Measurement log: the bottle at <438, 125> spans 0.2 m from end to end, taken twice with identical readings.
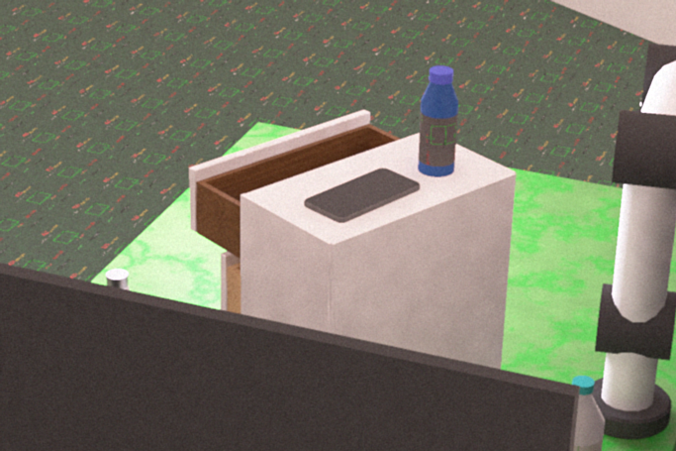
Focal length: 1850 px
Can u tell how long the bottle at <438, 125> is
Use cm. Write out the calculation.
Physical span ≈ 20.0 cm (from the question)
So the length is 20.0 cm.
